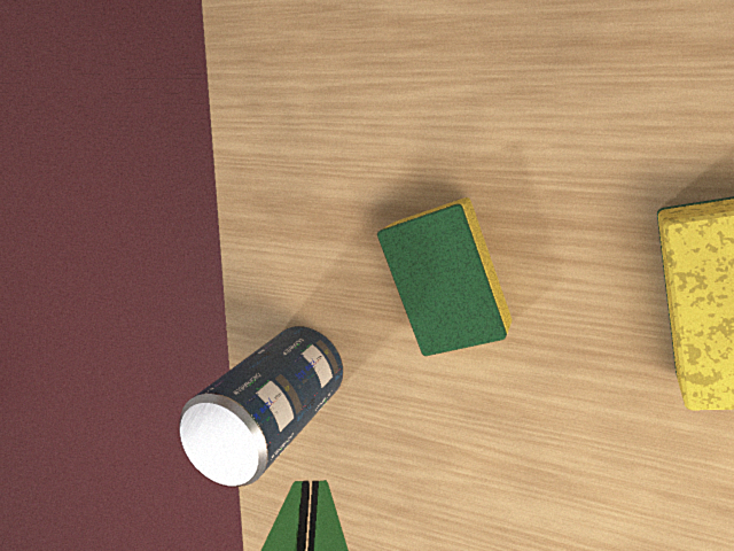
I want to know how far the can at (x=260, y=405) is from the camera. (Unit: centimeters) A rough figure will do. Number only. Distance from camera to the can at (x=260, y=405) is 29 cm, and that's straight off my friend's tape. 29
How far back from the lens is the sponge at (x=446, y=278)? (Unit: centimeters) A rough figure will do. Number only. 30
